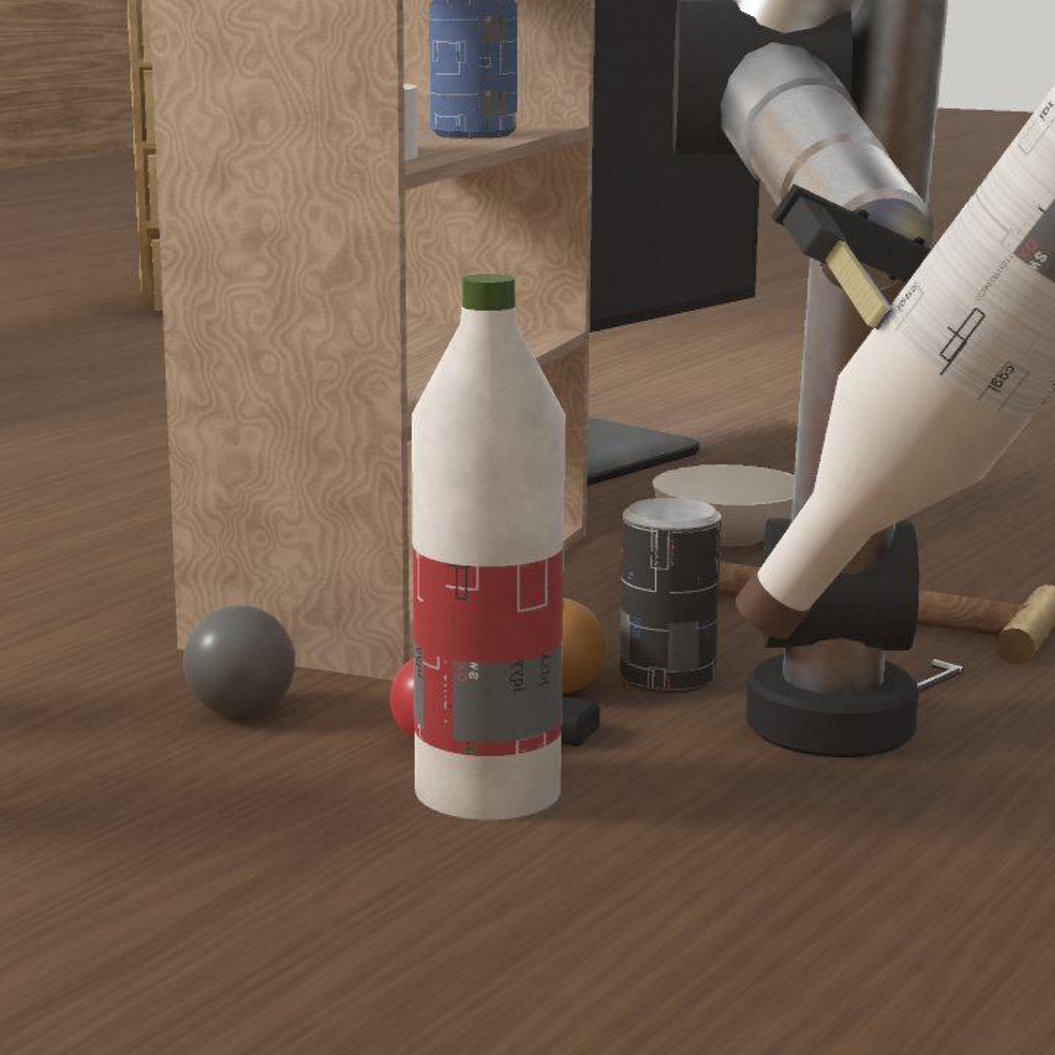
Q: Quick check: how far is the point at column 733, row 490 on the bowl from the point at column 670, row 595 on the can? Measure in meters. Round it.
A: 0.44 meters
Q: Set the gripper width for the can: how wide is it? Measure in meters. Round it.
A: 0.06 meters
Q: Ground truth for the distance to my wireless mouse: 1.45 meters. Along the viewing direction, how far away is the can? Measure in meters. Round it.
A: 1.35 meters
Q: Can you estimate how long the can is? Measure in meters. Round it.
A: 0.13 meters
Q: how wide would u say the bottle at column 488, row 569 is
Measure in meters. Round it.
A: 0.09 meters
